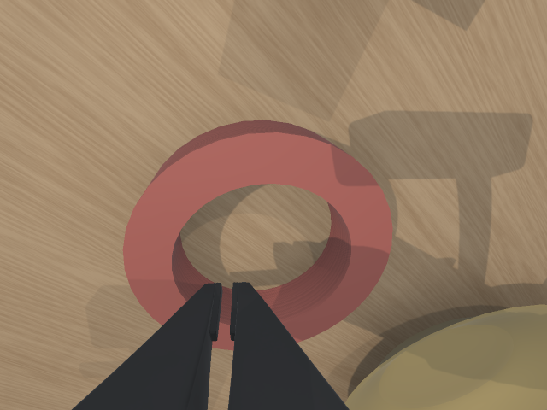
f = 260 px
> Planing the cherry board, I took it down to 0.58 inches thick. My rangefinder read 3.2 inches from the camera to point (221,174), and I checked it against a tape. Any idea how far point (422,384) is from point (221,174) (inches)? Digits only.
8.9
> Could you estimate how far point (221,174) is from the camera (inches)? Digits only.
3.2
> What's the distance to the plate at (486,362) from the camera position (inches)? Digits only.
7.9
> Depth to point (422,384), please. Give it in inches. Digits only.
8
